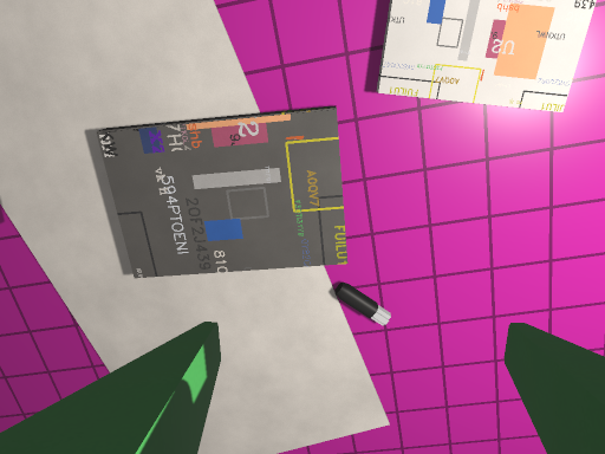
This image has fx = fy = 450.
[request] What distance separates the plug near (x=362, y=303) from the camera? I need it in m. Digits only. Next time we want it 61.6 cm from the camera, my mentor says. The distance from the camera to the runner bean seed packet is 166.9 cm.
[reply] 0.389
